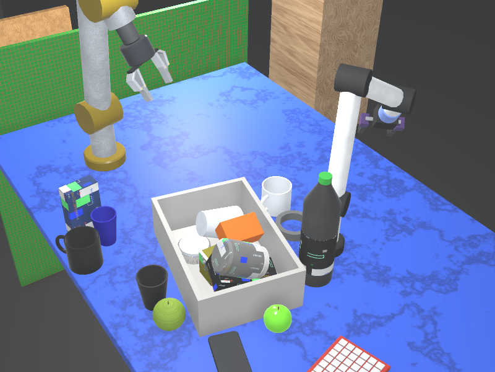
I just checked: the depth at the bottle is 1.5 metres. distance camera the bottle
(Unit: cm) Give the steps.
Depth: about 150.0 cm (from the question)
So the depth is 150.0 cm.
